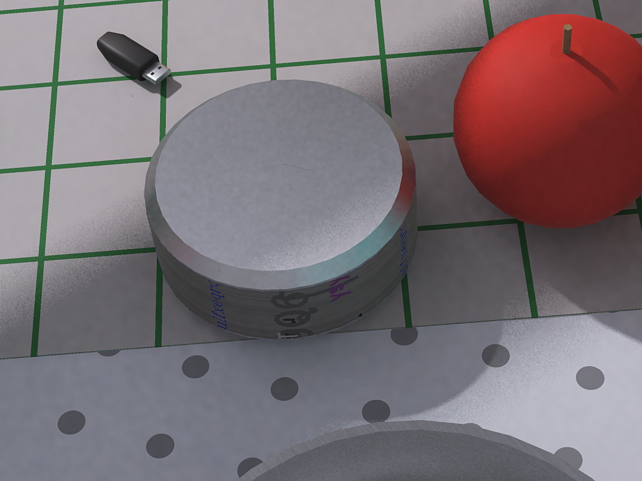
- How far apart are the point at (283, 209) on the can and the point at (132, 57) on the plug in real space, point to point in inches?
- roughly 4.5 in
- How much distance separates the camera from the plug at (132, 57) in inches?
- roughly 22.2 in
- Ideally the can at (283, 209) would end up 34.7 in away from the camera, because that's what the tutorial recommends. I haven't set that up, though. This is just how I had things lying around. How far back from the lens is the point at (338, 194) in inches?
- roughly 19.1 in
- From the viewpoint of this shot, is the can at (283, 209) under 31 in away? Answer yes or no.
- yes
